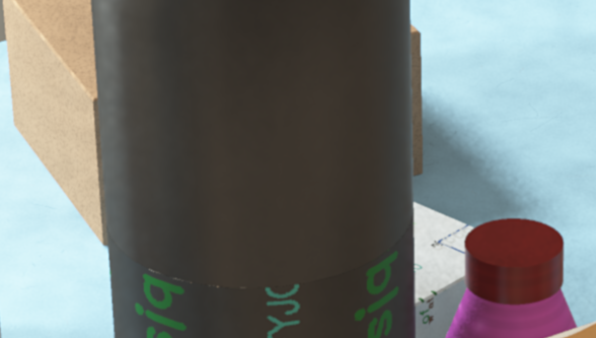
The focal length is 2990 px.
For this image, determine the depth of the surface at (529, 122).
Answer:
123.9 cm
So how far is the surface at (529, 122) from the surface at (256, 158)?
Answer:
45.3 cm
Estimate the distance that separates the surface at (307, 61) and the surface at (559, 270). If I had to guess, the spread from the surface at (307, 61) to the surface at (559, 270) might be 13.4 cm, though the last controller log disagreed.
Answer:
14.5 cm
